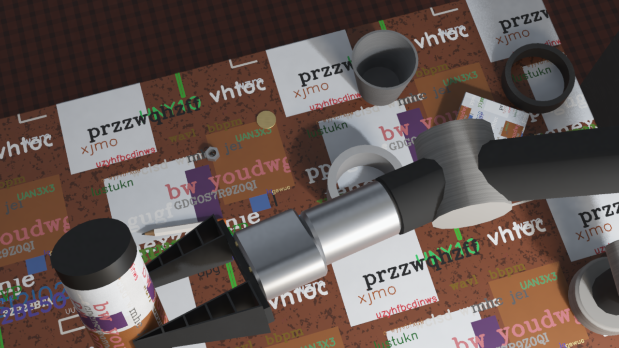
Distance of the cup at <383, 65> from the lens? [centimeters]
114
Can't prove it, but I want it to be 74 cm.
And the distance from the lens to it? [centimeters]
114
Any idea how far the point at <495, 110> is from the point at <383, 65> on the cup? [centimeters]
15.8
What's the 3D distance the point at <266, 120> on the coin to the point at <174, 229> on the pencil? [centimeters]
18.6
